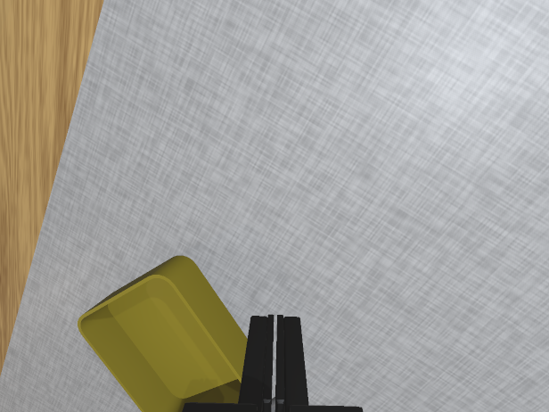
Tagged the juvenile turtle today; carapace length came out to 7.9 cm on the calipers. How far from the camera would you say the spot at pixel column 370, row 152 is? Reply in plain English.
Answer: 16.2 cm or so.
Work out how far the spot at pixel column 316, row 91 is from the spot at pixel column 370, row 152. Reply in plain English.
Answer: roughly 4.5 cm
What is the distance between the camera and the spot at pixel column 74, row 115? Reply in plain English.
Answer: Approximately 19.4 cm.
